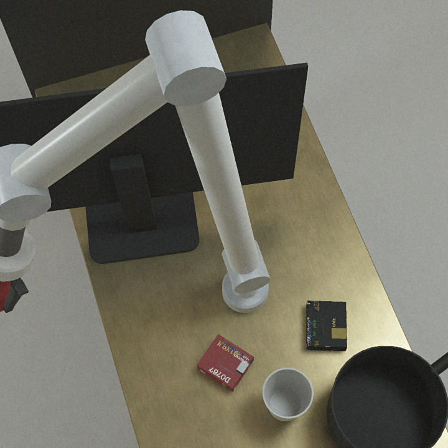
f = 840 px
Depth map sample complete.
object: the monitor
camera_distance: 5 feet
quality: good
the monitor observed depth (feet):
5
